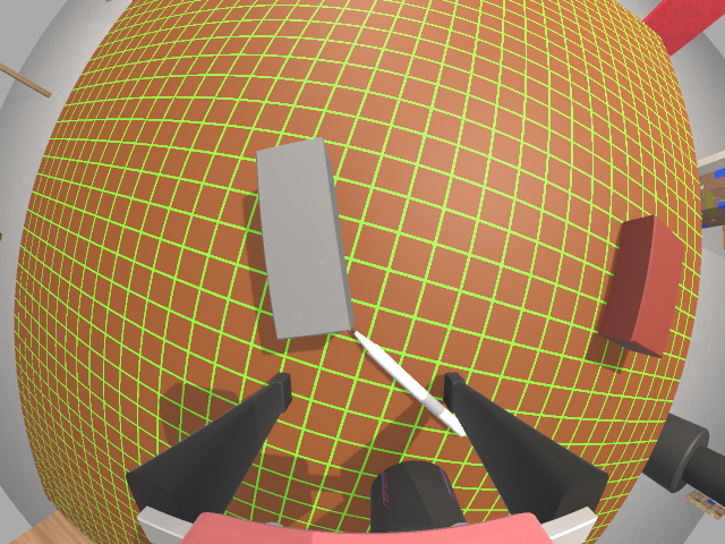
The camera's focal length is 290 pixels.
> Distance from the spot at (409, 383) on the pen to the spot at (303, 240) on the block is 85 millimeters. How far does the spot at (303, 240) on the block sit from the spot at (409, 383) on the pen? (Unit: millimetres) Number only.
85
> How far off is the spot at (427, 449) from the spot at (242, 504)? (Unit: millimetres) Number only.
130
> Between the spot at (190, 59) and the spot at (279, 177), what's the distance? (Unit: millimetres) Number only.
157
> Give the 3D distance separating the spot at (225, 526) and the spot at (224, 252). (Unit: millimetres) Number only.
139
